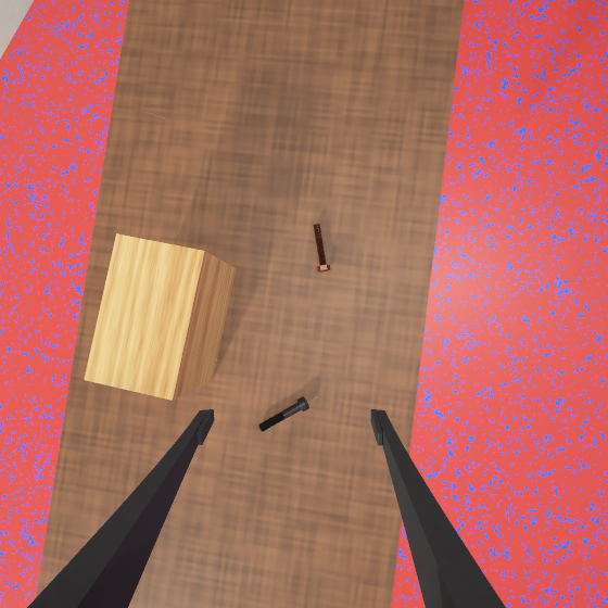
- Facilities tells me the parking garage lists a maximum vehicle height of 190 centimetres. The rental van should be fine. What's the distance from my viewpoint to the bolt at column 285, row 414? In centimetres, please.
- about 25.8 centimeters
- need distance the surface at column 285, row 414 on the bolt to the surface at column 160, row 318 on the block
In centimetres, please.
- about 10.7 centimeters
